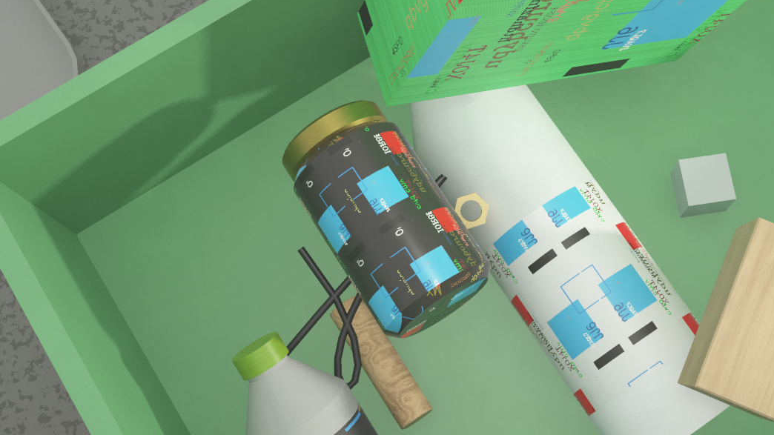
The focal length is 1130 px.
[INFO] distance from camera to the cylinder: 0.707 meters
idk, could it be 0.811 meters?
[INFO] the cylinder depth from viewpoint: 0.707 meters
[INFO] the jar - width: 0.07 meters
